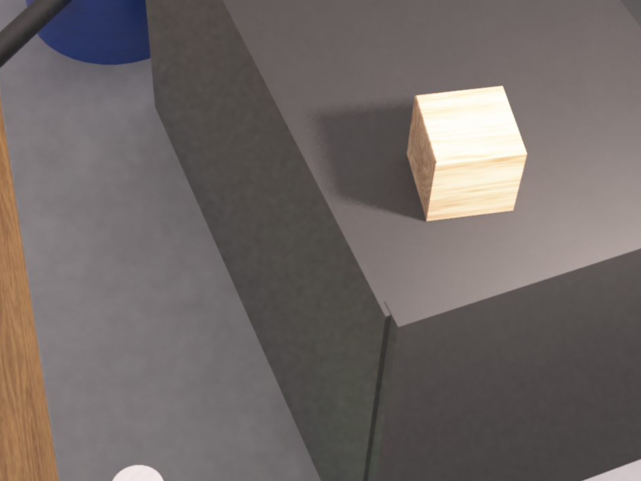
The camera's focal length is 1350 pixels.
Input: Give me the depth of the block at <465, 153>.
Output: 735 mm
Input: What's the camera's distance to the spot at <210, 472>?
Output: 1010 mm
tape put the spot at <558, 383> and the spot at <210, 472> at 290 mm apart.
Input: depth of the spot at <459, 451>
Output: 893 mm
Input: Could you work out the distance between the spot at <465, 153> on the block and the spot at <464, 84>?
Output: 114 mm
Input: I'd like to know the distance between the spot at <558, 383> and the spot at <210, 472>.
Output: 290 mm
